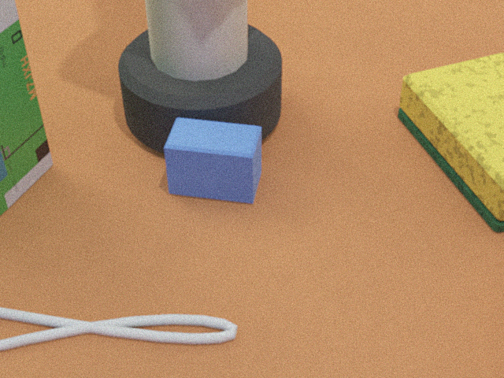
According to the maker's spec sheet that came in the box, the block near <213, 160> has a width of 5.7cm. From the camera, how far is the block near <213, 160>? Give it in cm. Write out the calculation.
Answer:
Physical size ≈ 5.7 cm, as given
Edge pixels: (165, 155), (261, 165)
Apparent size = √((261 - 165)² + (165 - 155)²) = 97 px
Focal length ≈ 790 px
Depth = focal length · physical size / apparent size = 790 · 5.7 / 97 = 46.4 cm
